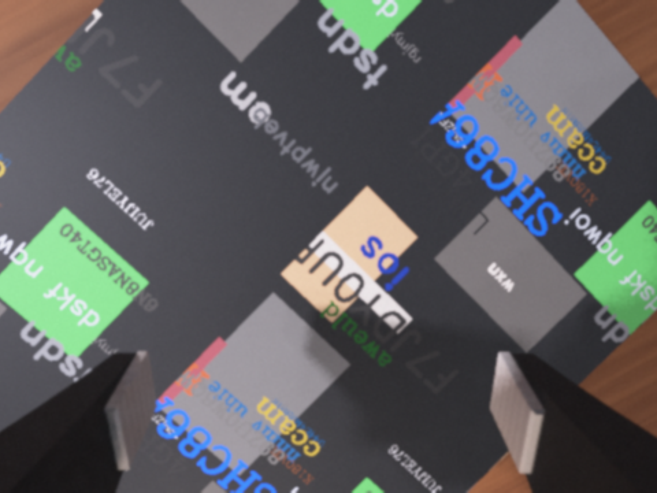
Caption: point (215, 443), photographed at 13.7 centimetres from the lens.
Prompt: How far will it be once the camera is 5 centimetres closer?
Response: 8.7 centimetres

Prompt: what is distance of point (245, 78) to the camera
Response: 12.5 centimetres

